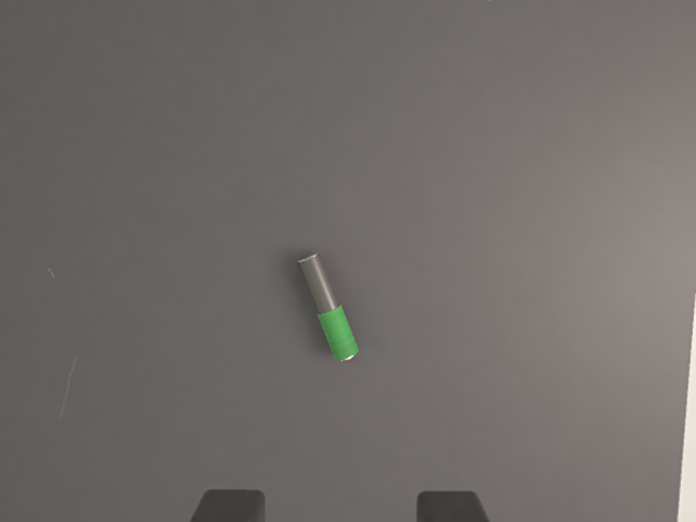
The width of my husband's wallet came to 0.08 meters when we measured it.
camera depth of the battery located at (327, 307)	0.22 meters
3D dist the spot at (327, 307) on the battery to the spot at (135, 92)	0.12 meters
